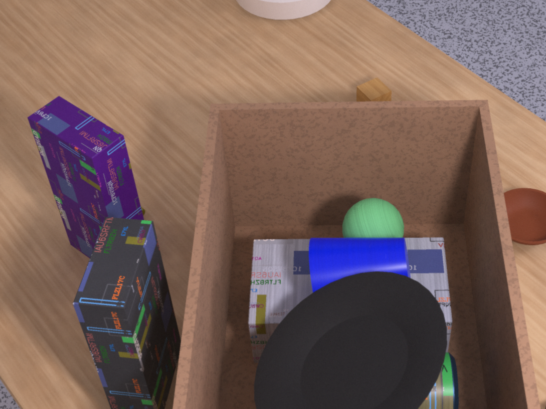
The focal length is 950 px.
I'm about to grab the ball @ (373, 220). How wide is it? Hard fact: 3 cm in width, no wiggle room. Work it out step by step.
True span ≈ 3.0 cm (given)
There's nothing to calculate: the width is 3.0 cm.
